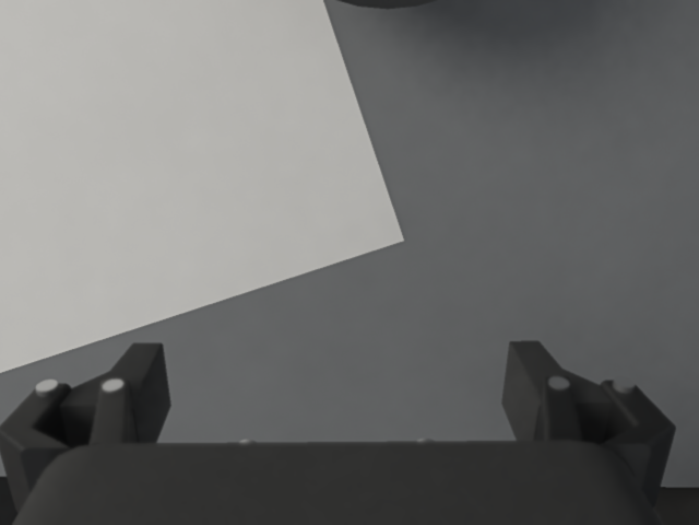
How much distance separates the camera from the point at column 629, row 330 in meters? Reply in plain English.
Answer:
The camera is 0.355 m from the point at column 629, row 330.
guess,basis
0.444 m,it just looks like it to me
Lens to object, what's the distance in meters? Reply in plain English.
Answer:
About 0.355 m.
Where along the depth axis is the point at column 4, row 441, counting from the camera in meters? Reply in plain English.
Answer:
0.129 m.
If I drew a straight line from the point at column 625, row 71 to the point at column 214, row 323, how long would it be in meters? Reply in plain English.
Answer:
About 0.241 m.
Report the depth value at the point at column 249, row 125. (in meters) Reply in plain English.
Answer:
Maybe 0.298 m.
